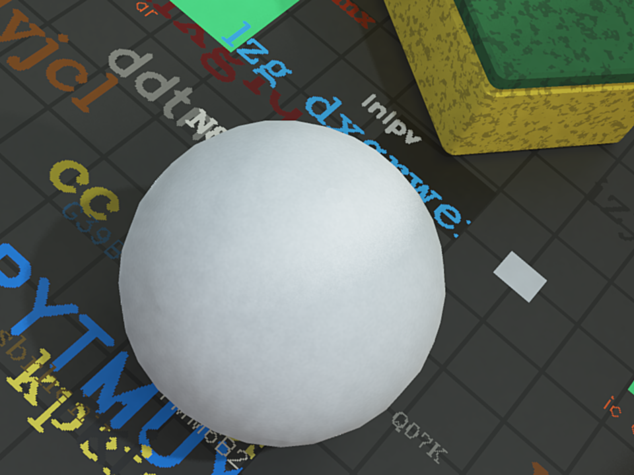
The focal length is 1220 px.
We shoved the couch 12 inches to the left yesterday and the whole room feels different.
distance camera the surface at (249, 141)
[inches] 9.2 inches.
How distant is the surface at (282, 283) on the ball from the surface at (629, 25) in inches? 6 inches.
